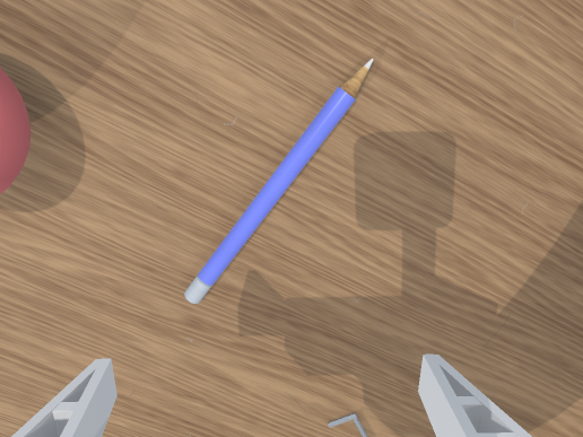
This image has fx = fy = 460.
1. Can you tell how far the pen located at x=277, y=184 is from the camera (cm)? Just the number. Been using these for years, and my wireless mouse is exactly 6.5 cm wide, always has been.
20.4
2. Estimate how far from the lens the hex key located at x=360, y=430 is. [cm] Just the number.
28.1
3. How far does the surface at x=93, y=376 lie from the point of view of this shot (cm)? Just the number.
10
